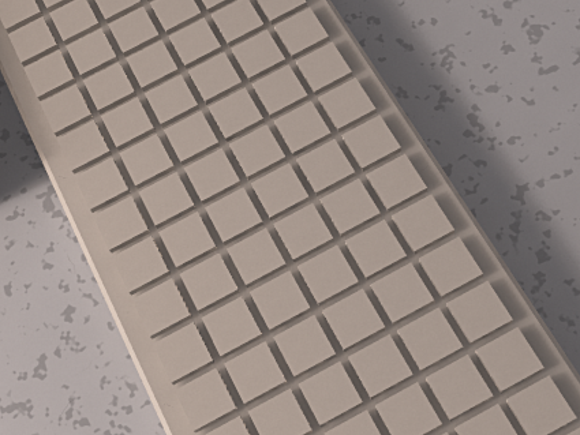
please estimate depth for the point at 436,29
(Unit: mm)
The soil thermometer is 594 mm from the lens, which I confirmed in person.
Depth: 397 millimeters.

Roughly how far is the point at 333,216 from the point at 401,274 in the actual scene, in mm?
approx 33 millimeters

